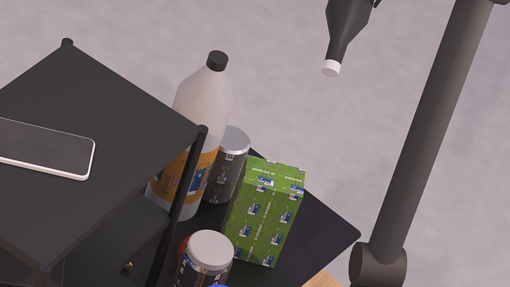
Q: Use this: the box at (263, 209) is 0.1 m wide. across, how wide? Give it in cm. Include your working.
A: Actual span = 10.0 cm (your figure)
Answer: 10.0 cm
